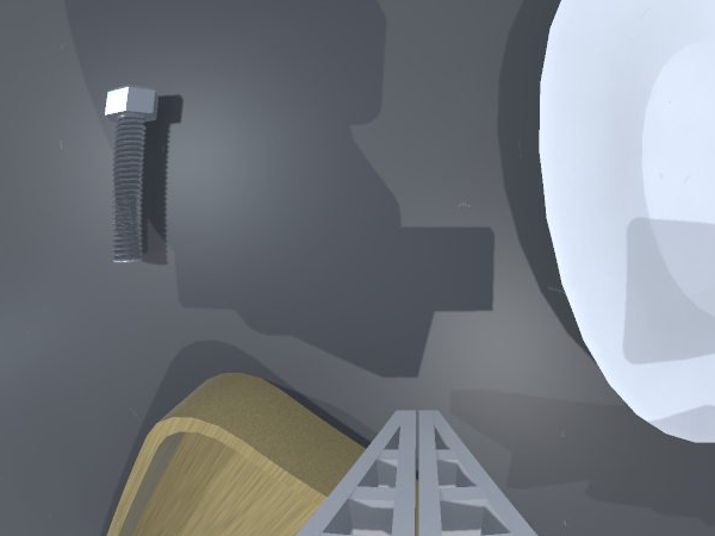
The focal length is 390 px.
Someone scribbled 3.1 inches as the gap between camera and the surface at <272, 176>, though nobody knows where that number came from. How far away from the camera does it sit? 4.1 inches
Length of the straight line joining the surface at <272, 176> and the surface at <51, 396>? 5.8 inches
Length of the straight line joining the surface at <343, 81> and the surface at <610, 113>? 2.8 inches
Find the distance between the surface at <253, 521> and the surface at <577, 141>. 6.3 inches
